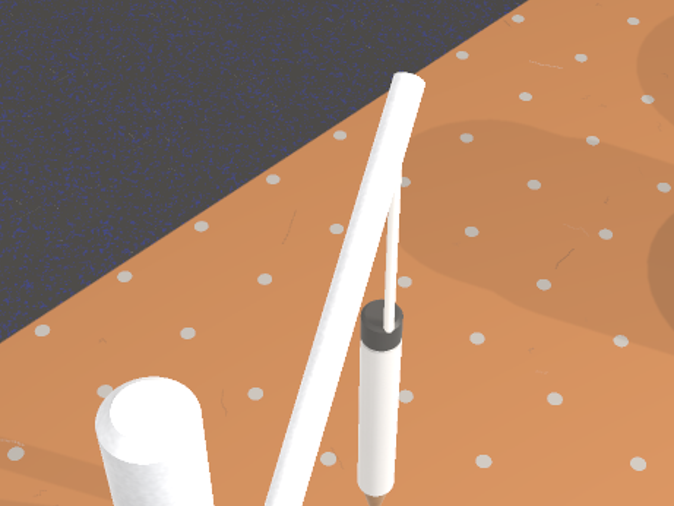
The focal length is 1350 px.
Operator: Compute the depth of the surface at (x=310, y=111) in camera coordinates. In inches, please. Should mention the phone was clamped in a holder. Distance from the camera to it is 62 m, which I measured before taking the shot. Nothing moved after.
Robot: 62 m can't be right. It looks like about 62.4in.
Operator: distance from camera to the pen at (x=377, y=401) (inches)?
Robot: 13.5in.
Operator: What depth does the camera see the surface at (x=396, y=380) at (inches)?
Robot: 13.3in.
